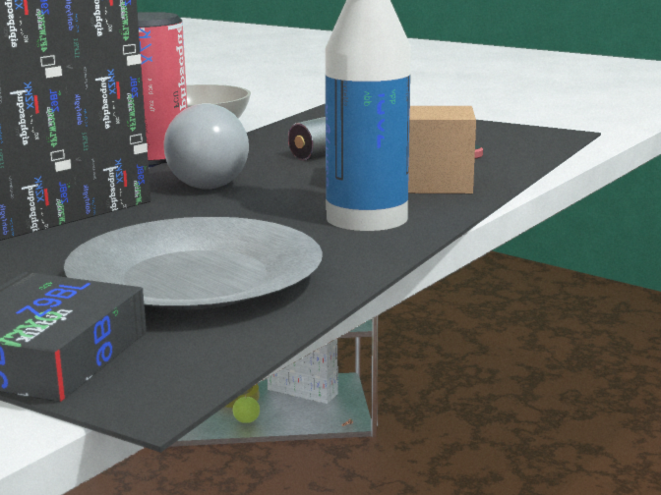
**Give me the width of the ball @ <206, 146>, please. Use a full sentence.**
The physical width of the ball @ <206, 146> comes out to 64 millimetres.

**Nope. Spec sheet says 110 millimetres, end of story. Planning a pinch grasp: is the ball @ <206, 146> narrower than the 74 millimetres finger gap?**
nope

